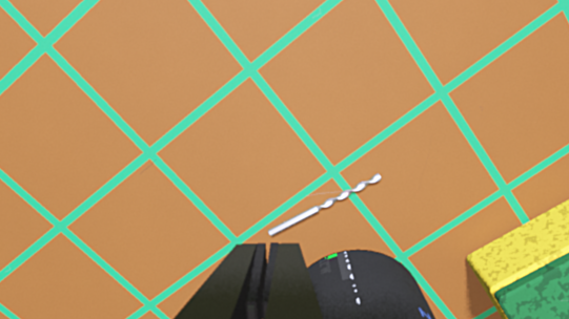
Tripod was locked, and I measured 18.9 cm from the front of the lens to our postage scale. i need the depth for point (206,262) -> 19.2 cm
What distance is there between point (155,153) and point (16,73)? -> 6 cm
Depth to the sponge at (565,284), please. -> 15.6 cm
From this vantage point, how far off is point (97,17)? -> 15.7 cm
